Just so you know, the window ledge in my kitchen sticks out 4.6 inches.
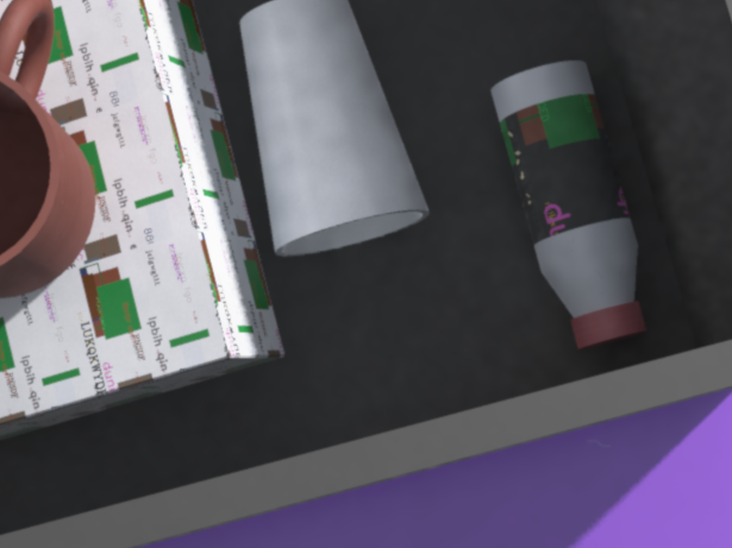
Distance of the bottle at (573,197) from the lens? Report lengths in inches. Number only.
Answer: 28.1
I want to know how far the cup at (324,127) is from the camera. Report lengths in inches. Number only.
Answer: 27.5
